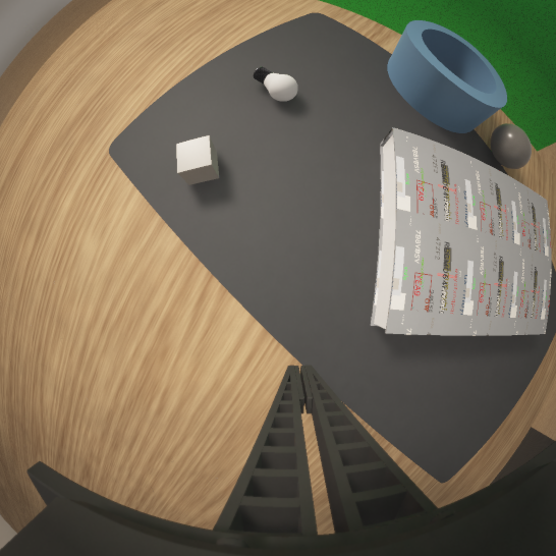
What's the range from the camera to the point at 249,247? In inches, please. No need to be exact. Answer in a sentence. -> The point at 249,247 has a depth from the camera of 6 inches.
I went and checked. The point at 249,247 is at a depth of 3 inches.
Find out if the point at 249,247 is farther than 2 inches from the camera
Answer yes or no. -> Yes.
